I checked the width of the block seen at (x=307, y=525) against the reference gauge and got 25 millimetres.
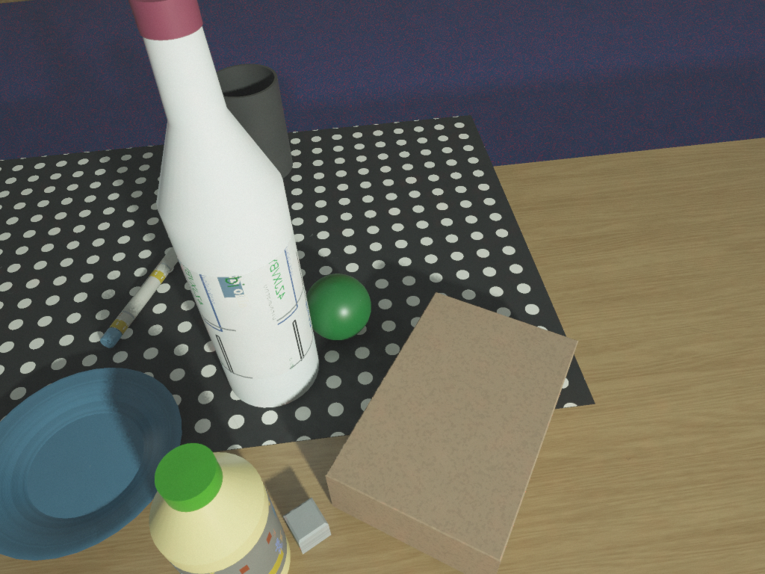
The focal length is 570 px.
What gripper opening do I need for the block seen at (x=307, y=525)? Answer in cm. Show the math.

Real span = 2.5 cm (your figure)
So the width is 2.5 cm.
